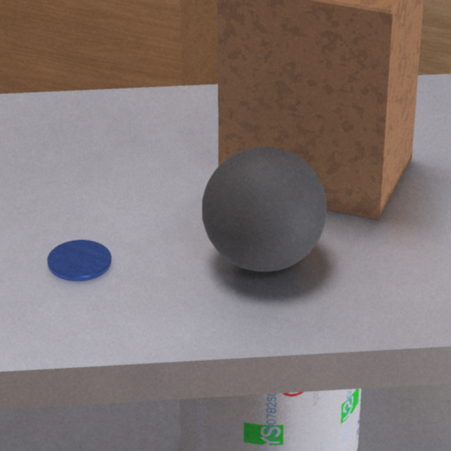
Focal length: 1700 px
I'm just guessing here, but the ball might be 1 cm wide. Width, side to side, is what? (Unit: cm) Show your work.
Depth ≈ 57.1 cm
Opposite edges: (202, 208), (326, 208)
Size in pixels = 326 − 202 = 124 px
Real size = depth × size in pixels ÷ focal length = 57.1 × 124 ÷ 1700 = 4.2 cm
